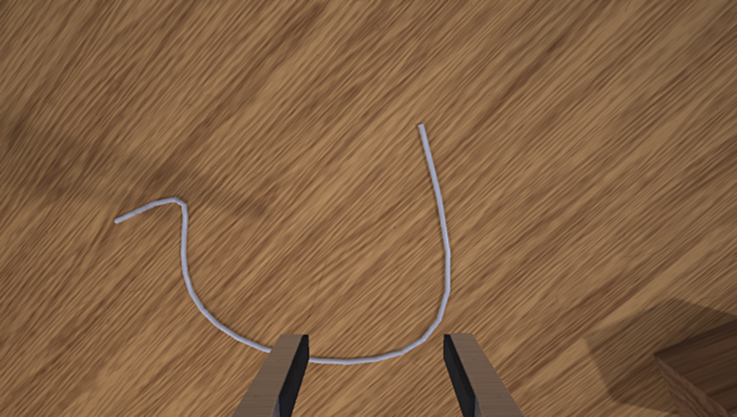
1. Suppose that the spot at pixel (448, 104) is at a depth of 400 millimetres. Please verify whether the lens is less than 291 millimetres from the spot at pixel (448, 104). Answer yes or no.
no
